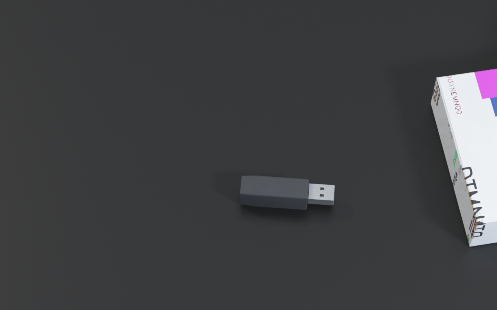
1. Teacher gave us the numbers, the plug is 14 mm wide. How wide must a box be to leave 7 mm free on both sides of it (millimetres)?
28 mm
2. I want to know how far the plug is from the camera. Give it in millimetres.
616 mm
